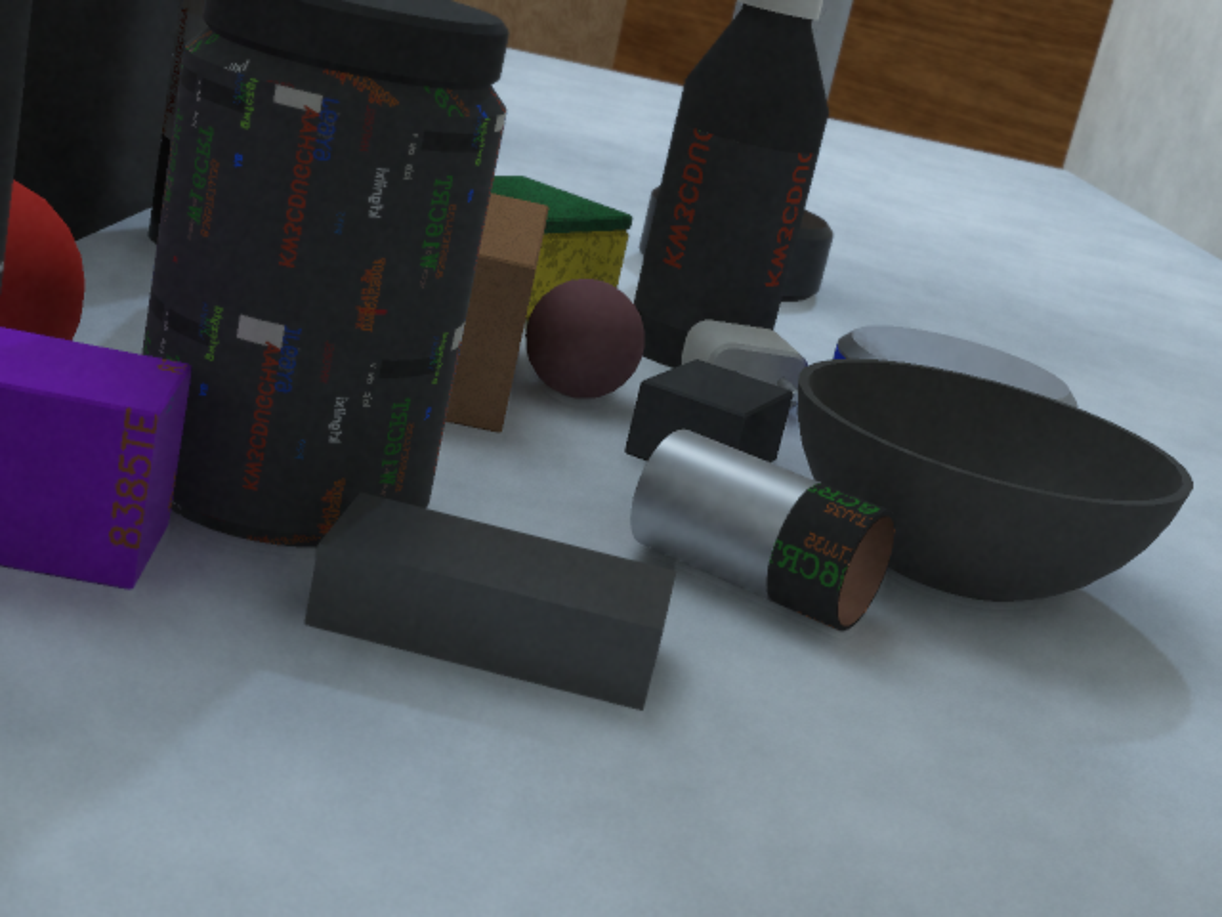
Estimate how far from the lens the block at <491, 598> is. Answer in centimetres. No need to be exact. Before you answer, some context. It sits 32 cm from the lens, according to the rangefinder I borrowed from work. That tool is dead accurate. 32 cm
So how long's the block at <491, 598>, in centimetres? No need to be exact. about 7 cm
